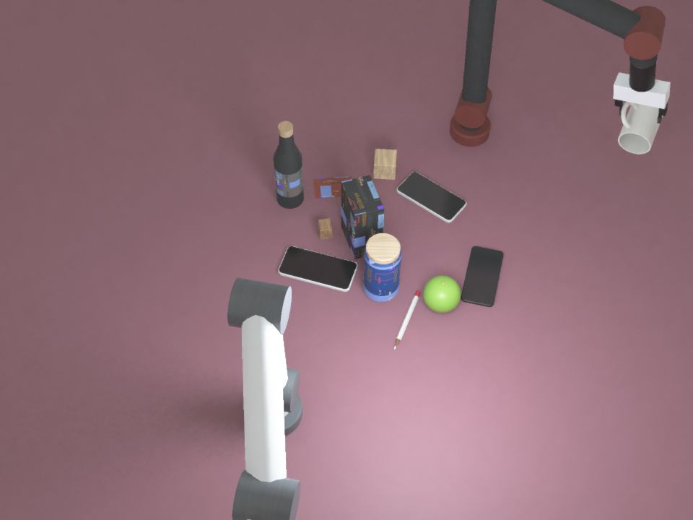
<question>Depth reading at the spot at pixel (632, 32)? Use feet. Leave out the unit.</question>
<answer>6.6</answer>
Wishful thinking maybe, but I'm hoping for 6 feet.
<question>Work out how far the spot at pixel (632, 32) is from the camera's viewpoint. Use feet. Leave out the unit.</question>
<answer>6.6</answer>
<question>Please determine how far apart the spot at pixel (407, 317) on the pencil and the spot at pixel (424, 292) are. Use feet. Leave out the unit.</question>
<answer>0.2</answer>
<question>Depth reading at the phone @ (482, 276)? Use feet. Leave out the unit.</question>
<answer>7.3</answer>
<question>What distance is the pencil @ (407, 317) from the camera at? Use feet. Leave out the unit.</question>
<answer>7.1</answer>
